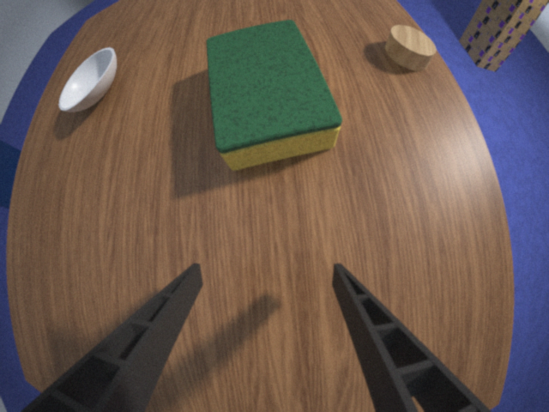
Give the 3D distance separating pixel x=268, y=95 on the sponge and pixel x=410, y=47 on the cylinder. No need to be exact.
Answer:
14cm
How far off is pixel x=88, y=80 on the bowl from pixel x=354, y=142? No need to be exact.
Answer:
31cm
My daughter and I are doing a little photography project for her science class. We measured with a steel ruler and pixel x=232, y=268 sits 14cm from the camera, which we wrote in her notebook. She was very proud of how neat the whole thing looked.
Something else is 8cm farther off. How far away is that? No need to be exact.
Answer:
22cm
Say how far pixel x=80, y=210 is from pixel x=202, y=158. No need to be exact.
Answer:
14cm
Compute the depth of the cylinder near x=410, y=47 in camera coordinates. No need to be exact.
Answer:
14cm
